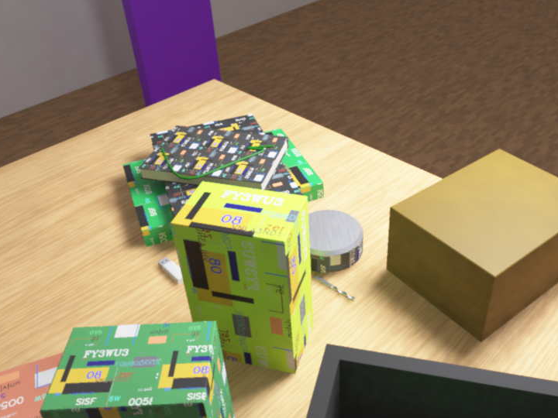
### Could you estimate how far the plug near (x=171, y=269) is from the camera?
Approx. 68.4cm.

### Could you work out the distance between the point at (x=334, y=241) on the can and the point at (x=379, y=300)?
Approx. 8.5cm.

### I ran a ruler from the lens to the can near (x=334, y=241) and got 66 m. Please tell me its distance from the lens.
It looks closer to 66.2cm, so I'd double-check that 66 m.

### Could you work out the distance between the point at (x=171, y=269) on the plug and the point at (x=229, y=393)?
Approx. 26.5cm.

